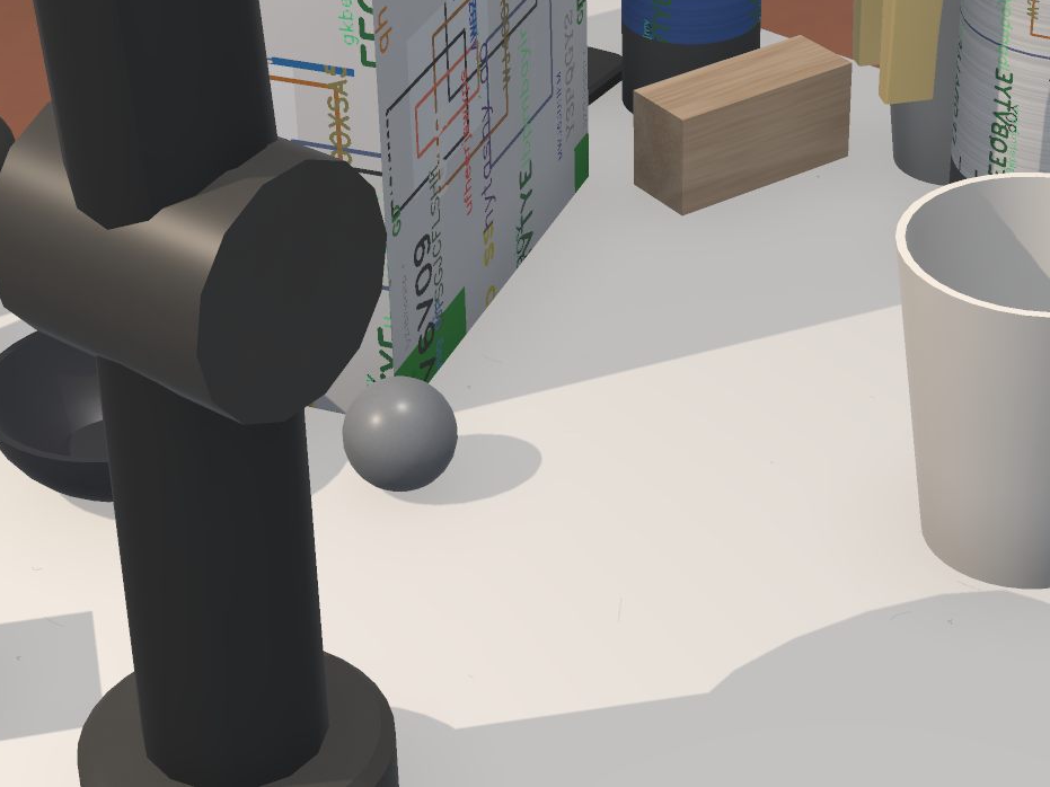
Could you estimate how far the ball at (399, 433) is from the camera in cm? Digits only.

89.7

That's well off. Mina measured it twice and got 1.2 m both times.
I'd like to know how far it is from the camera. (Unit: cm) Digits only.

120

